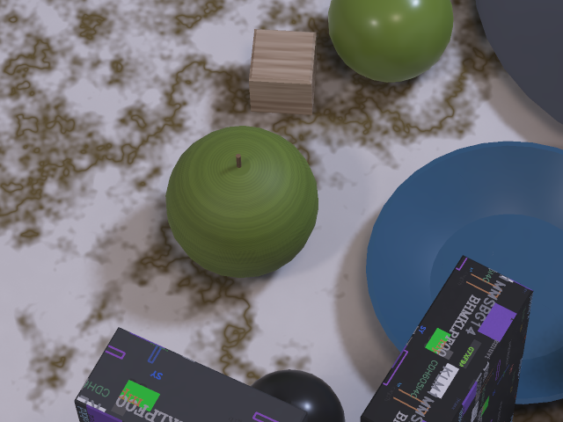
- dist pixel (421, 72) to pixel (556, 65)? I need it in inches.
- approx 3.1 in
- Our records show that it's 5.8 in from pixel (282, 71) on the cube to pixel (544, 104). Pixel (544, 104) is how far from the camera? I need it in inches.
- 47.5 in.
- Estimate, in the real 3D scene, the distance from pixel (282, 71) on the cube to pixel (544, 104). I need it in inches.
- You said it's 5.8 in.
